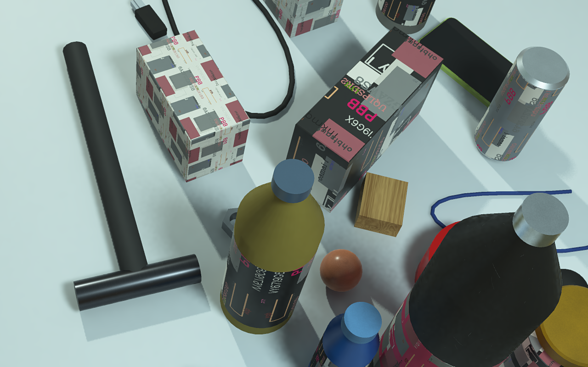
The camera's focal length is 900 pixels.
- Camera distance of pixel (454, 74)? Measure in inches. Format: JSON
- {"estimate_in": 39.5}
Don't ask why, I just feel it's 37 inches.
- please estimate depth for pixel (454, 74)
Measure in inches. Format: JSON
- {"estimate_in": 39.5}
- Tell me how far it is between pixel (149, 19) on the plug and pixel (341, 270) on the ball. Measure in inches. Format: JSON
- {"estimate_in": 14.1}
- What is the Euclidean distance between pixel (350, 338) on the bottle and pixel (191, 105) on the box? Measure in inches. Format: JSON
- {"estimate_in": 11}
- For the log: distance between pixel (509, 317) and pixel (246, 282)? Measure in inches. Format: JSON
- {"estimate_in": 9.1}
